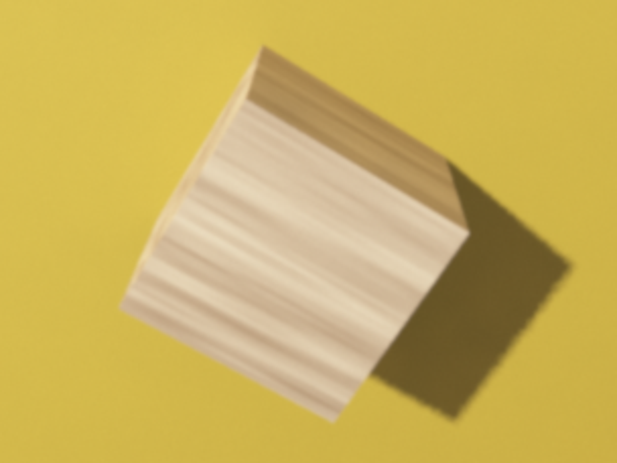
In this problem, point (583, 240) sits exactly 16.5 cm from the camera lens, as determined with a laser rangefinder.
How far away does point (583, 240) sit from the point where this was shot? 16.5 cm, going by the figure you gave.
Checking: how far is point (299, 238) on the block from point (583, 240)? It comes to 5.5 cm.
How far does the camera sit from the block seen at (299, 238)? That's 13.2 cm.
